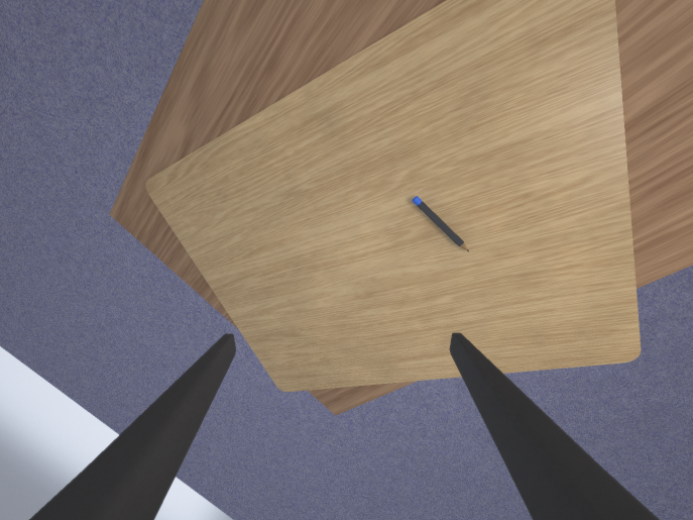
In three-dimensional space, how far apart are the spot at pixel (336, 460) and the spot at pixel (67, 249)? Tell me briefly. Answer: That's roughly 262.5 cm.
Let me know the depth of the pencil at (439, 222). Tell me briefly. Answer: Somewhere near 30.4 cm.
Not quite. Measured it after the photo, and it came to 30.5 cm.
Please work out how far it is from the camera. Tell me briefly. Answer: 30.5 cm, going by the figure you gave.
